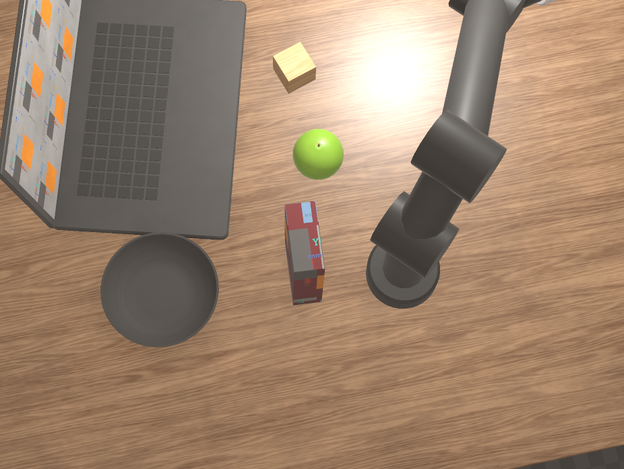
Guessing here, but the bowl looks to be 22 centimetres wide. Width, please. It's about 16 centimetres across.
